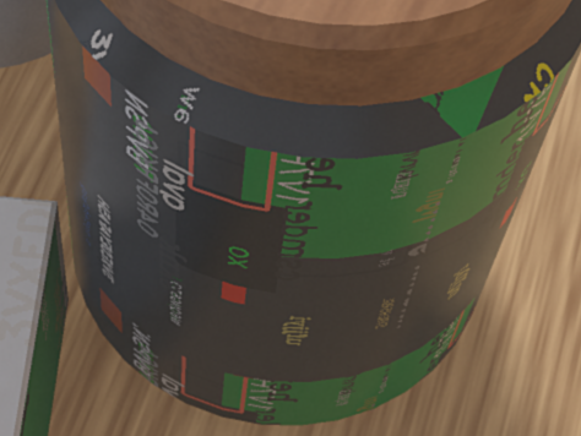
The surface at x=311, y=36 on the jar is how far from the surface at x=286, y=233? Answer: 0.038 metres
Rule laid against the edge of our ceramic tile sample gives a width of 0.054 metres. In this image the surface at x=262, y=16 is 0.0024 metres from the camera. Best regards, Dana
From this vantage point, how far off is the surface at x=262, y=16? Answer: That 0.0024 metres doesn't fit this picture. I'd estimate 0.163 metres.
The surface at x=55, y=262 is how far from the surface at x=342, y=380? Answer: 0.051 metres
